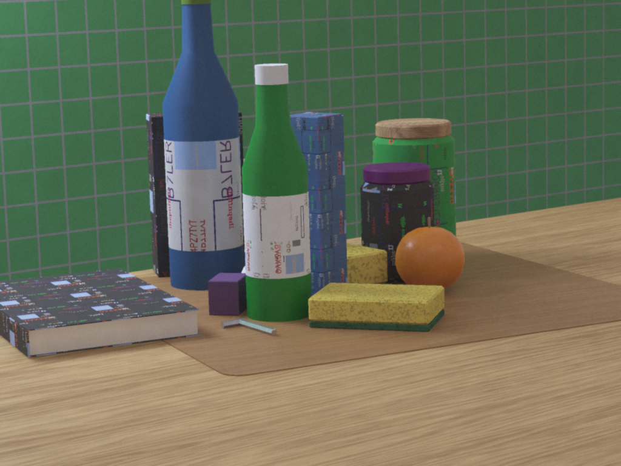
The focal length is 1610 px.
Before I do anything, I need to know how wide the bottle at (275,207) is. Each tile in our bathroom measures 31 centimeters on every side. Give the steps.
Depth ≈ 145.5 cm
Edge pixels: (242, 193), (307, 191)
Span in pixels = √((307 − 242)² + (193 − 191)²) = 65 px
Actual span = depth × span in pixels ÷ focal length = 145.5 × 65 ÷ 1610 = 5.9 cm
